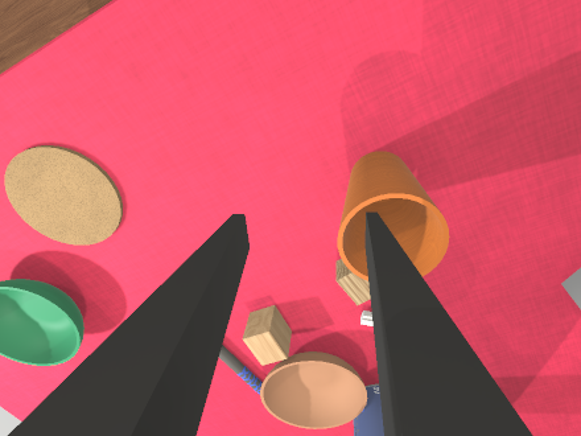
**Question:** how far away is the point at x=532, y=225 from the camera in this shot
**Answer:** 29.9 cm

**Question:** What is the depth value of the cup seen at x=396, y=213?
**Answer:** 28.2 cm

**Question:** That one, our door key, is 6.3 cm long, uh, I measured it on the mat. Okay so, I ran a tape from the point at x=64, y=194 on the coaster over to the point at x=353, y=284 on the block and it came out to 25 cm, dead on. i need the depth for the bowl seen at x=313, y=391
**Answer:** 43.6 cm

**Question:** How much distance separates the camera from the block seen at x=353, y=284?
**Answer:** 32 cm

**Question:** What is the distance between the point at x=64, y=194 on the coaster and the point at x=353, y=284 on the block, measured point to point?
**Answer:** 25 cm

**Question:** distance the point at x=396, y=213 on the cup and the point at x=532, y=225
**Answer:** 12.4 cm

